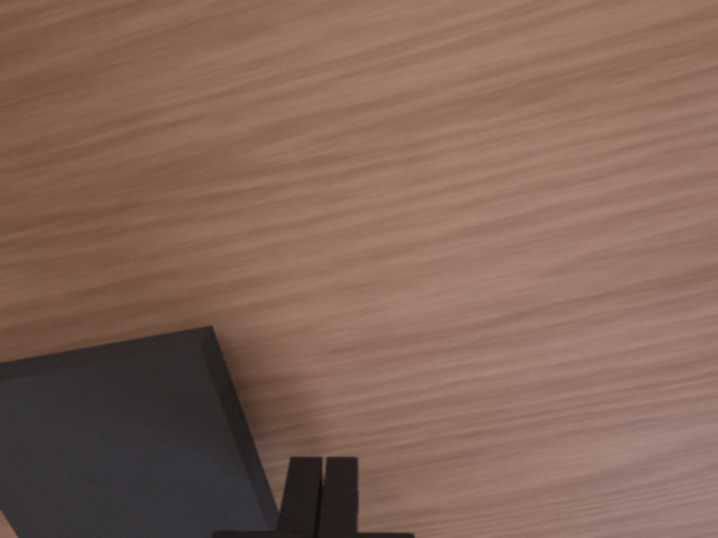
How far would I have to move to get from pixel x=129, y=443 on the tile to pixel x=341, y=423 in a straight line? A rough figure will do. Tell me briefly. Just about 0.05 meters.
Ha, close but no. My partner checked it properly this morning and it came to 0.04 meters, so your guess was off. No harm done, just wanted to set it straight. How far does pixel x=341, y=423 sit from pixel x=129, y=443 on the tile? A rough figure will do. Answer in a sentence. No need to estimate: it's 0.04 meters.
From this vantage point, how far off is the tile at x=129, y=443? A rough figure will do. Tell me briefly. Depth: 0.09 meters.
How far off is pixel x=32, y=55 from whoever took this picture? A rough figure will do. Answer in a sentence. It's 0.08 meters away.
